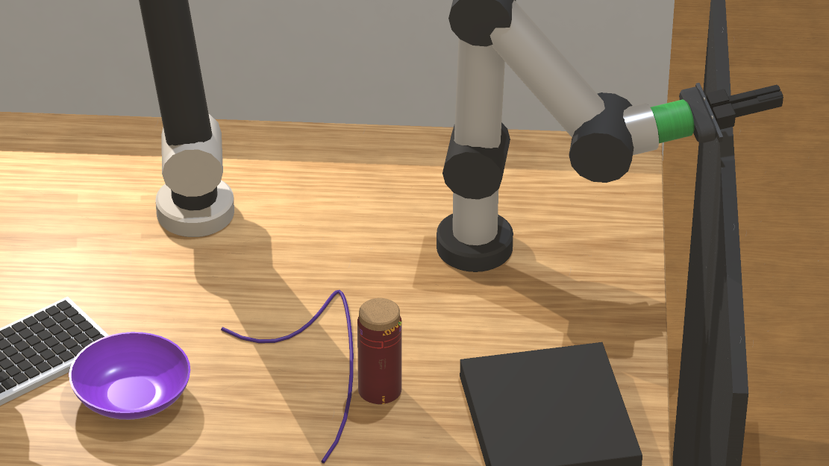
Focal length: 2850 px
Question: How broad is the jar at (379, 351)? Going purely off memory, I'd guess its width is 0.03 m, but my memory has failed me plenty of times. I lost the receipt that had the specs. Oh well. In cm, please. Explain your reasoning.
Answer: Distance from the camera ≈ 394.3 cm
Opposite edges: (357, 351), (401, 351)
Span in pixels = 401 - 357 = 44 px
Actual span = distance from the camera · span in pixels / focal length = 394.3 · 44 / 2850 = 6.1 cm
